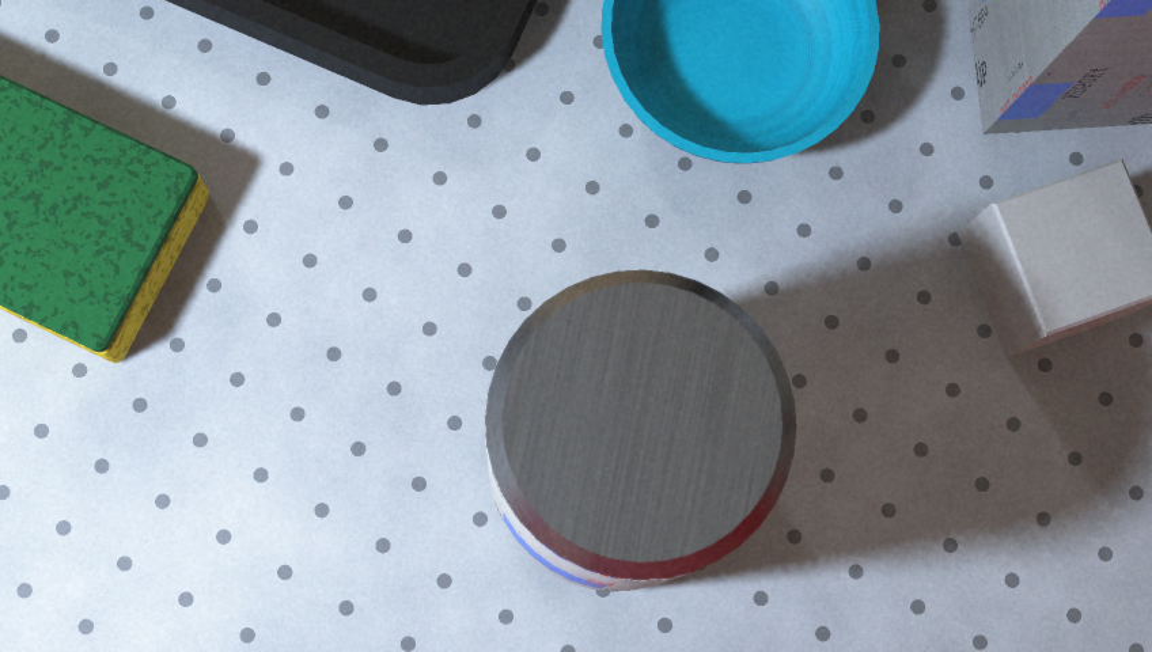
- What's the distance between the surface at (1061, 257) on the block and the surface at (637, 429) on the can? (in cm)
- 15.4 centimeters
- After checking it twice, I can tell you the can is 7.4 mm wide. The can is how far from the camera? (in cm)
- 41.9 centimeters
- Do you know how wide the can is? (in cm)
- That 7.4 mm doesn't fit this picture. I'd estimate 7.4 centimeters.
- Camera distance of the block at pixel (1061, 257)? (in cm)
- 50.2 centimeters
